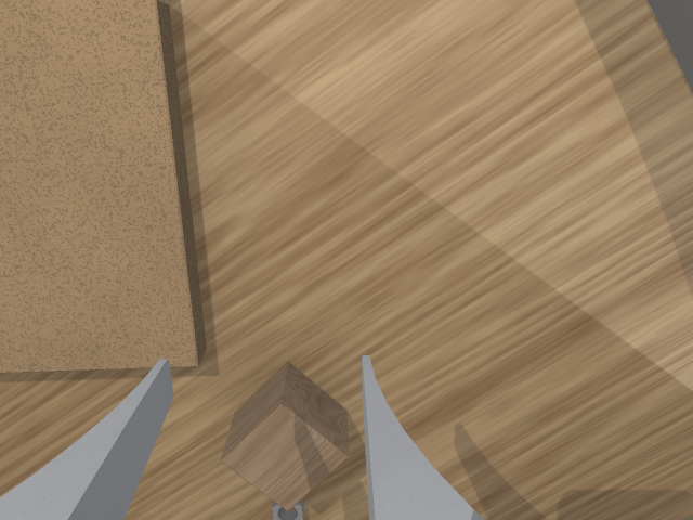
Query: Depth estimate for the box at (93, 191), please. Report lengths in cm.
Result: Approx. 25 centimetres
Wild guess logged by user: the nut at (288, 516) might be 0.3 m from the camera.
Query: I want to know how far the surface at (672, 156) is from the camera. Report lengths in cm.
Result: Approx. 27.1 centimetres
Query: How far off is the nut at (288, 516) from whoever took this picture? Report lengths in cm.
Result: Approx. 32.3 centimetres
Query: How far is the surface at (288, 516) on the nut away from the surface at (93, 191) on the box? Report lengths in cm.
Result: Approx. 20.1 centimetres
